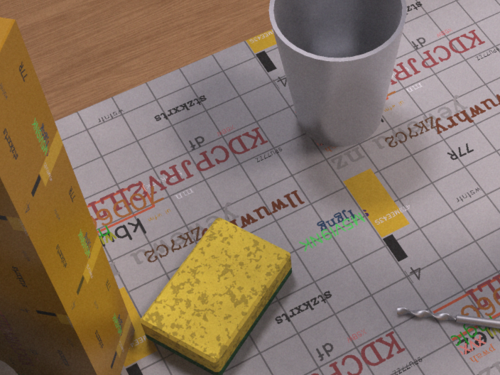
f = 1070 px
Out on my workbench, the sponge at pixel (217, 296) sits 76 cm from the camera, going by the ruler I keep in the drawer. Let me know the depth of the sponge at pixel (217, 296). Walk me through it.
Depth ≈ 76.0 cm (from the question)
No estimate is needed, so the answer is 76.0 cm.
